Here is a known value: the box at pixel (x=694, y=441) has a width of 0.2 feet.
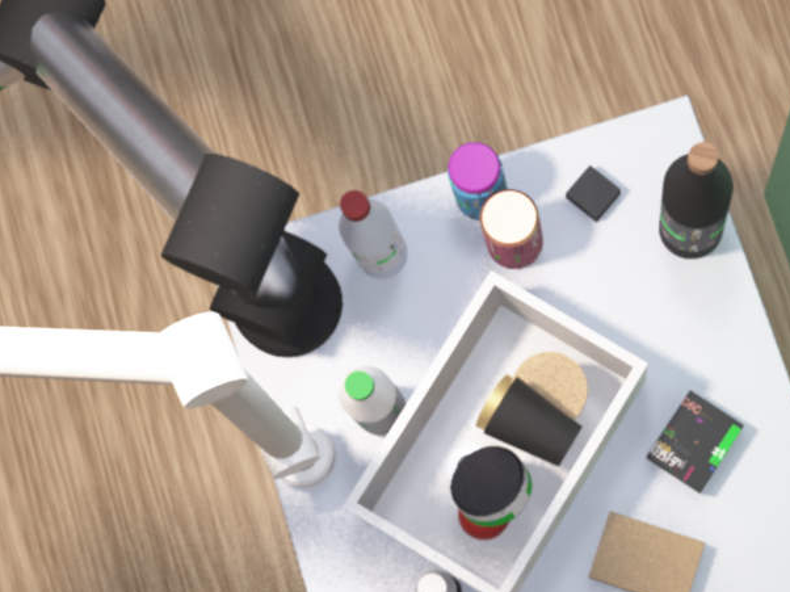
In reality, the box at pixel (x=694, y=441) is 0.2 feet wide.
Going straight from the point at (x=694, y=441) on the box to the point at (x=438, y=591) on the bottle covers 1 foot.
